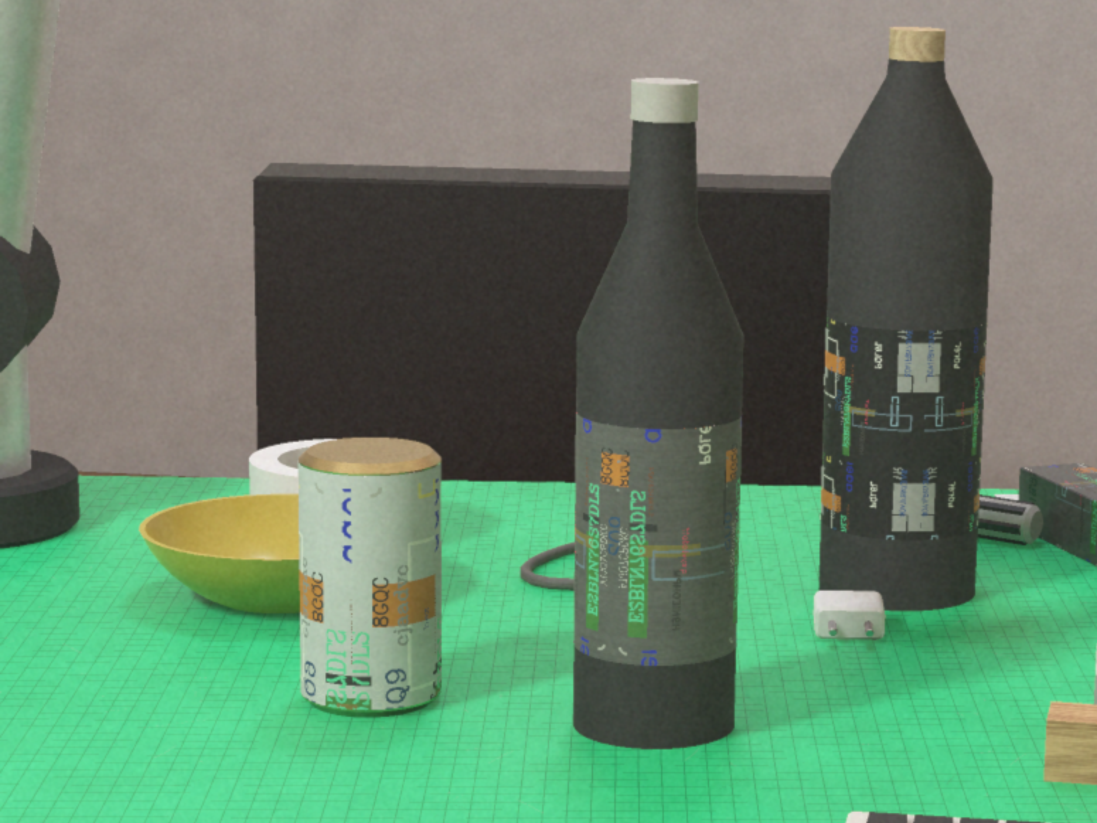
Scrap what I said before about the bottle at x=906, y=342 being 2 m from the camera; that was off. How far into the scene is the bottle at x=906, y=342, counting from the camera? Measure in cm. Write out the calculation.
Physical span ≈ 8.6 cm
Opposite edges: (827, 316), (985, 322)
Span in pixels = √((985 - 827)² + (322 - 316)²) = 158 px
Focal length ≈ 2860 px
Distance = focal length × physical span / span in pixels = 2860 × 8.6 / 158 = 155.7 cm
